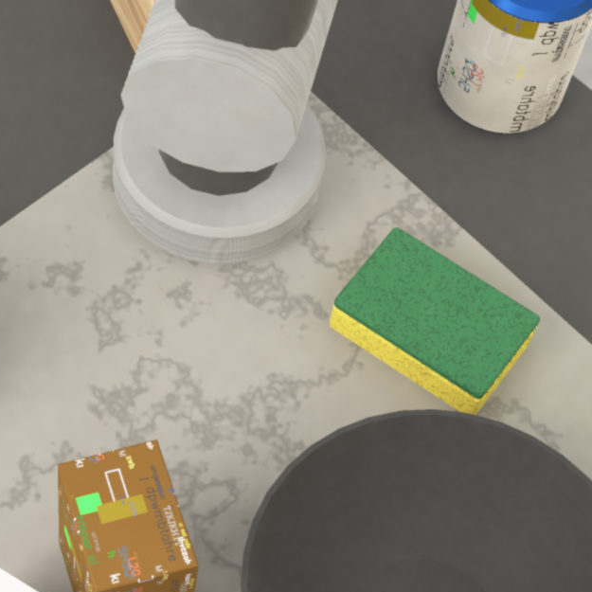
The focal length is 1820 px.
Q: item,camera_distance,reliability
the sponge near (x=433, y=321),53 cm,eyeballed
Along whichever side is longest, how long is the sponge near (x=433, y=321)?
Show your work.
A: Depth ~ 96.6 cm
Edge pixels: (358, 271), (509, 370)
Size in pixels = sqrt((509 - 358)**2 + (370 - 271)**2) = 181 px
Physical size = depth * size in pixels / focal length = 96.6 * 181 / 1820 = 9.6 cm
